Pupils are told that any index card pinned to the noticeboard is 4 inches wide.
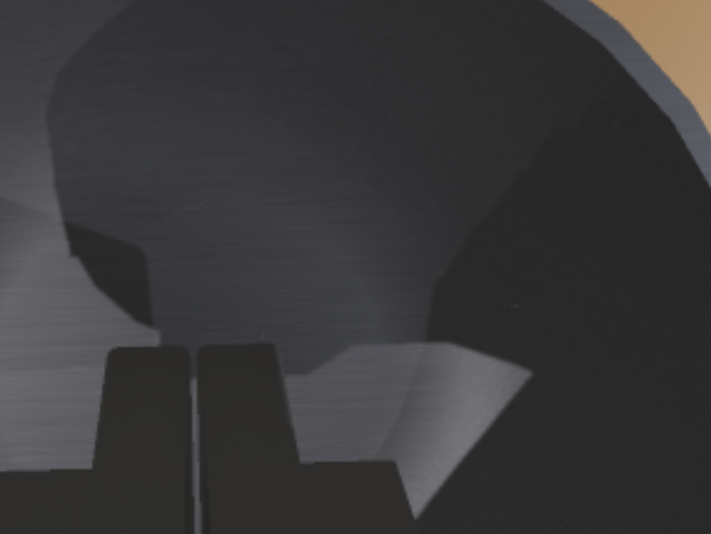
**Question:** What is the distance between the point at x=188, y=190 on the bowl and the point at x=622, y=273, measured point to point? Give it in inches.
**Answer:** 2.6

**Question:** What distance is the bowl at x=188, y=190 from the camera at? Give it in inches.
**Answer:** 6.1

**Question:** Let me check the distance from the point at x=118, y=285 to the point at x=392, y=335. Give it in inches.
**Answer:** 1.9

